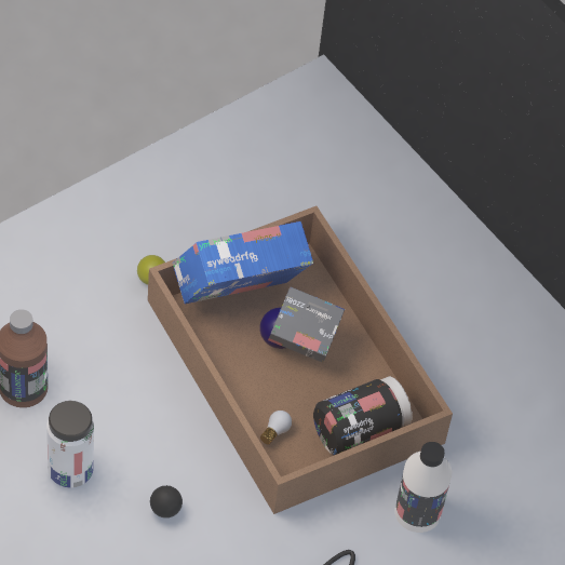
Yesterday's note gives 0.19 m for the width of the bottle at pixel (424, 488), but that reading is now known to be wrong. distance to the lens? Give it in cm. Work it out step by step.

Physical span ~ 6.0 cm
Endpoints: (401, 481), (447, 492)
Span in pixels = sqrt((447 - 401)**2 + (492 - 481)**2) = 47 px
Focal length ~ 2320 px
Depth = focal length * physical span / span in pixels = 2320 * 6.0 / 47 = 296.2 cm
